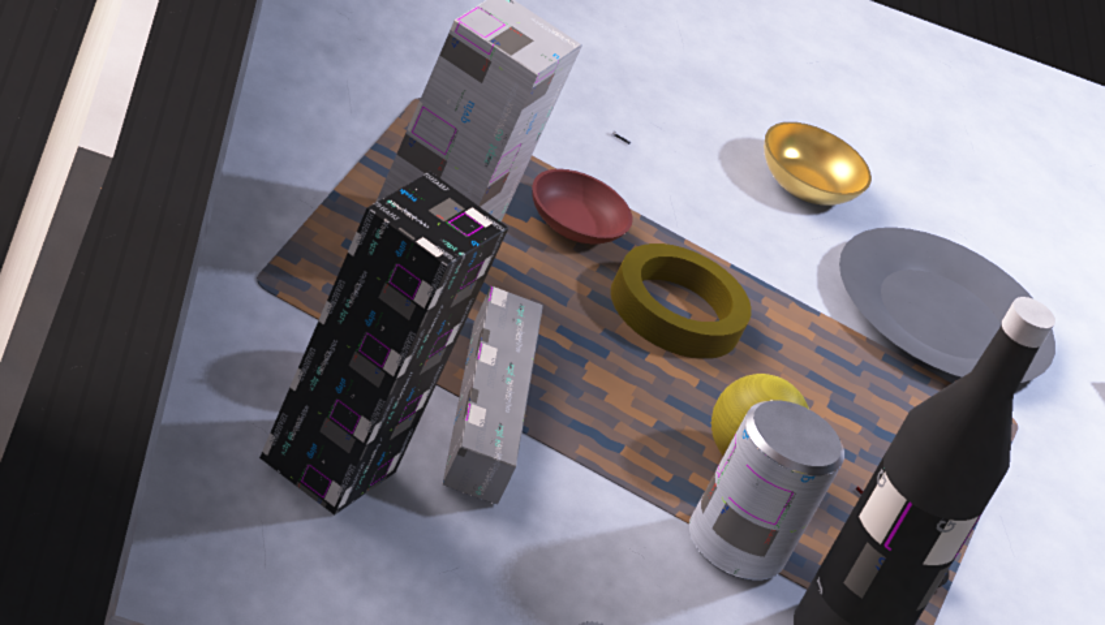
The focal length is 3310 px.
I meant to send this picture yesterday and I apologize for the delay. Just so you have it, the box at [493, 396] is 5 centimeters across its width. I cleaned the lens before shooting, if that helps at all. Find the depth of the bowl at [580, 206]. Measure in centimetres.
Roughly 285 centimeters
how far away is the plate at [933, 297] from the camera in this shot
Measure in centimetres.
Roughly 295 centimeters
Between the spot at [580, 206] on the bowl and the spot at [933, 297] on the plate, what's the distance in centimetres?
Roughly 34 centimeters
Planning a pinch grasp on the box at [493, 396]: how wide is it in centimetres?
5 centimeters
